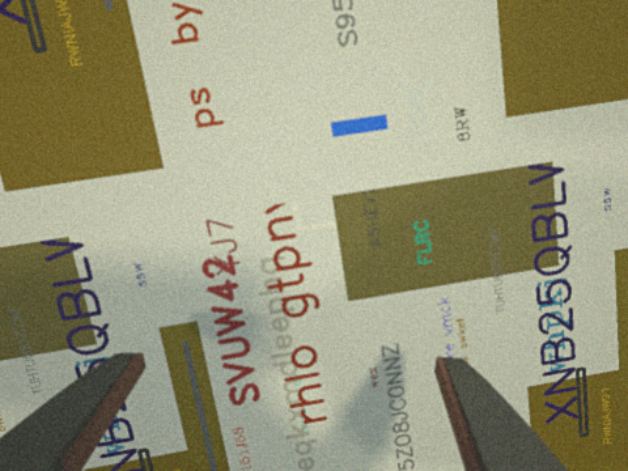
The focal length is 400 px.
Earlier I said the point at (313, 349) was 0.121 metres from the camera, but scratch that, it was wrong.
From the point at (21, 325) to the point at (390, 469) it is 0.113 metres.
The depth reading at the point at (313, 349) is 0.115 metres.
